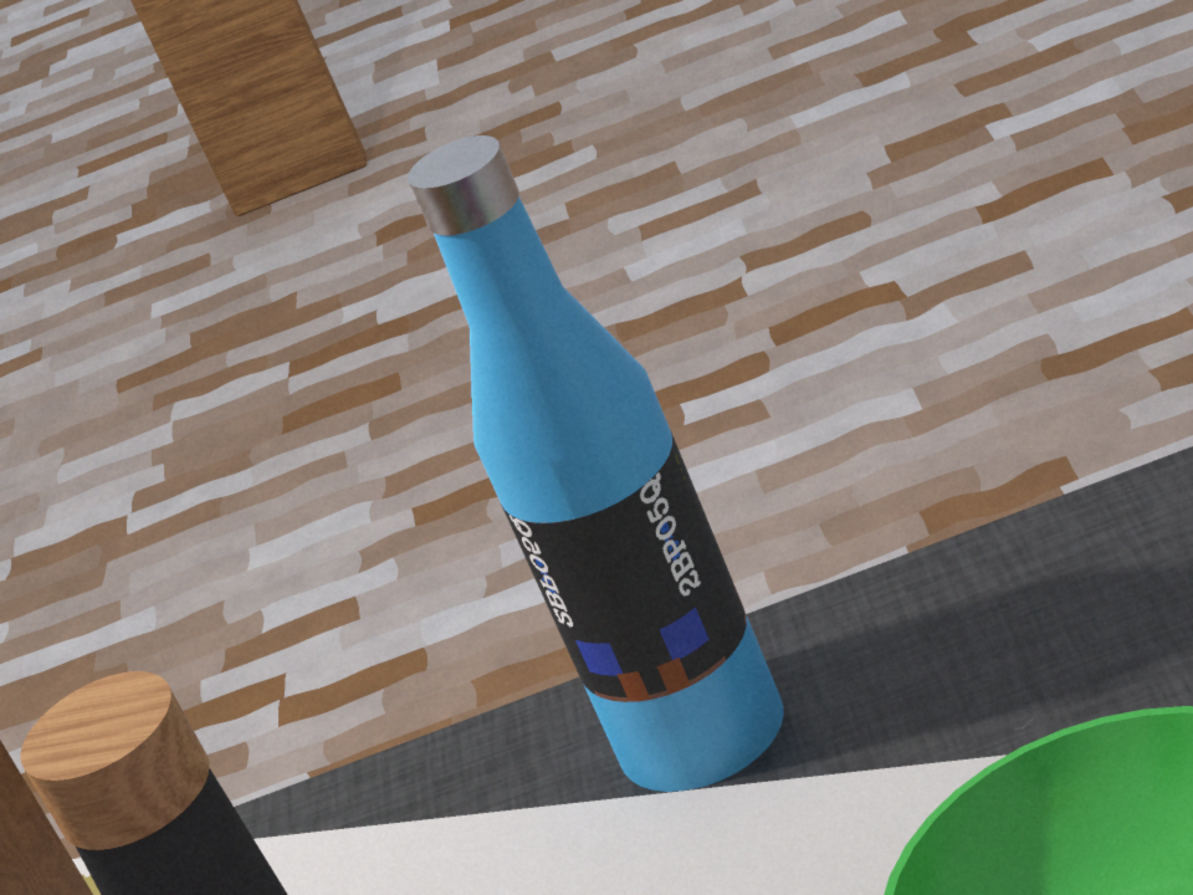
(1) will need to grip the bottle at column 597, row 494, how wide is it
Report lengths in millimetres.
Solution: Just about 59 mm.
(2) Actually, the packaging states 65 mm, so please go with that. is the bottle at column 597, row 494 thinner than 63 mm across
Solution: no
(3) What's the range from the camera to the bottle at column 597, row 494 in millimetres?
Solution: Depth: 962 mm.
